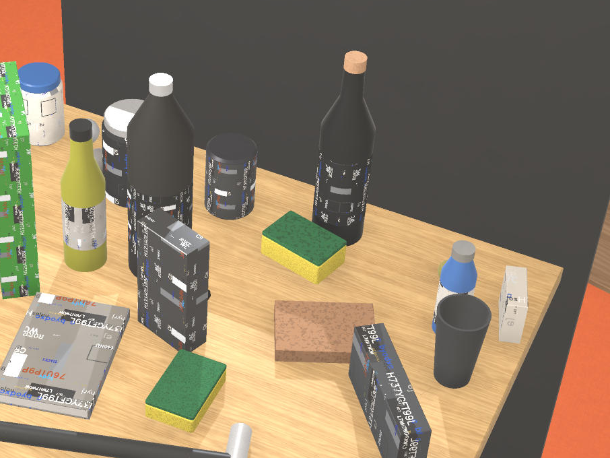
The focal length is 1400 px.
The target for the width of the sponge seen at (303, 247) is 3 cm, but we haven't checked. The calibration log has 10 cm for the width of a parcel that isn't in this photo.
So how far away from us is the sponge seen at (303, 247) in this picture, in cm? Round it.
195
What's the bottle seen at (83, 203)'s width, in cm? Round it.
6
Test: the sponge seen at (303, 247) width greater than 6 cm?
yes
